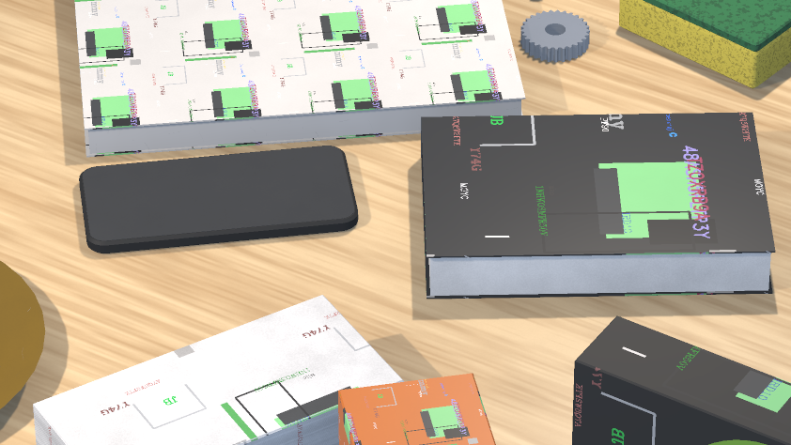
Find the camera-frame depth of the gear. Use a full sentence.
The z-distance from the camera to the gear is 2.1 meters.
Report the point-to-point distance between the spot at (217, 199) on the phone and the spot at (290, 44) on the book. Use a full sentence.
The spot at (217, 199) on the phone and the spot at (290, 44) on the book are 0.13 meters apart.
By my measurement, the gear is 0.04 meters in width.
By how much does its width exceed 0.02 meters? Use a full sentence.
It works out to 0.02 meters.
